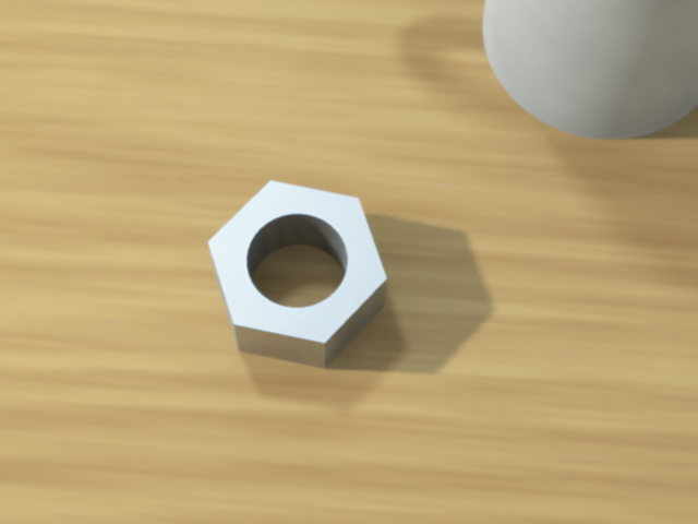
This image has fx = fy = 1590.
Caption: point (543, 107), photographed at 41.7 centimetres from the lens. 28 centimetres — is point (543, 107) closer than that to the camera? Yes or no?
No

